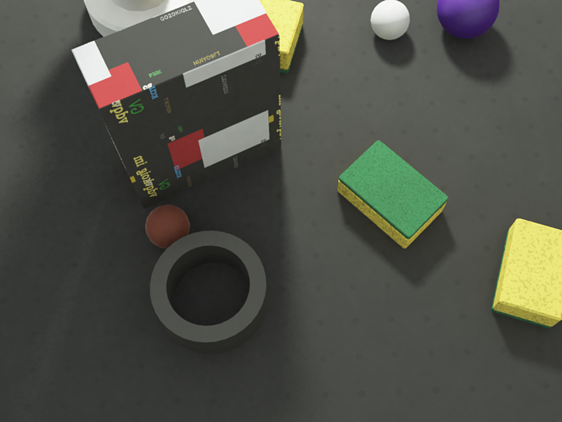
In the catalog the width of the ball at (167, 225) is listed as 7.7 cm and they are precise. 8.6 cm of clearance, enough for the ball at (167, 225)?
yes
